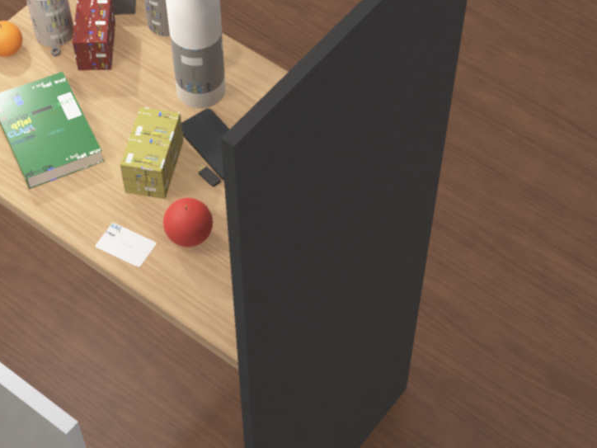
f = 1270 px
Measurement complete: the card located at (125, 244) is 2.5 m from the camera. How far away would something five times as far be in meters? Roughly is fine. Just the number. 12.5
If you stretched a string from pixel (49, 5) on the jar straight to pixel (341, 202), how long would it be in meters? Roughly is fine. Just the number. 0.8
